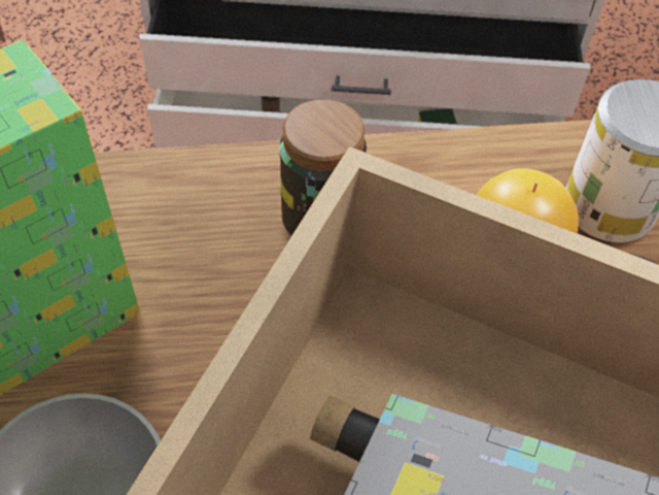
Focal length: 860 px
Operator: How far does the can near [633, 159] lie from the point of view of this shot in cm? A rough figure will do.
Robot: About 60 cm from the camera.
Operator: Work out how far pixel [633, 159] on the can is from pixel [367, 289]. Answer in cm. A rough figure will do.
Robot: My estimate is 21 cm.
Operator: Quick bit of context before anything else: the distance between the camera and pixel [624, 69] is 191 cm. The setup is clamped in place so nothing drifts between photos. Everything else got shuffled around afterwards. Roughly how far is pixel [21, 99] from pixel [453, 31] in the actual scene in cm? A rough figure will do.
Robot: I get 132 cm.
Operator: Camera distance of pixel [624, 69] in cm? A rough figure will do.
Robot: The stated value is 191 cm.
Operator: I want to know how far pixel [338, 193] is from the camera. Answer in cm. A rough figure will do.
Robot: The camera is 55 cm from pixel [338, 193].
